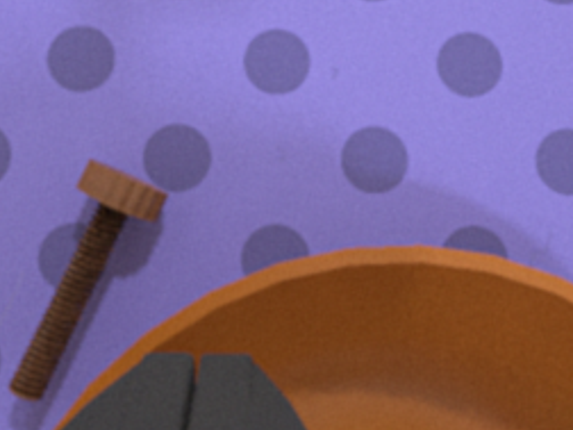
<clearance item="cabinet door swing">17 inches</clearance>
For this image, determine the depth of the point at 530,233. Close to 6 inches.
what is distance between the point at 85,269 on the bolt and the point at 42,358 That's roughly 0.8 inches.
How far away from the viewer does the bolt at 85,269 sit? 5.3 inches from the camera.
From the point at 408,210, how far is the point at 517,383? They're about 1.7 inches apart.
